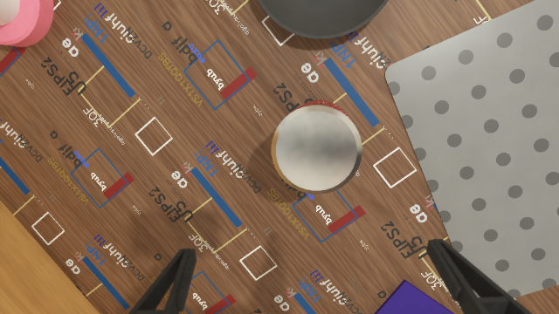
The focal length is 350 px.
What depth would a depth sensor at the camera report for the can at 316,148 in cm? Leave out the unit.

25.3

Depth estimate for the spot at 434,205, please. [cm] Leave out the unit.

37.2

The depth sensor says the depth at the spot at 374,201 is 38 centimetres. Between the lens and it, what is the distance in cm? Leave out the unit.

38

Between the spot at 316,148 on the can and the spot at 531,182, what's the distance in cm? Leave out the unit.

24.8

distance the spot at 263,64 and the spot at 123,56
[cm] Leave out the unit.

15.4

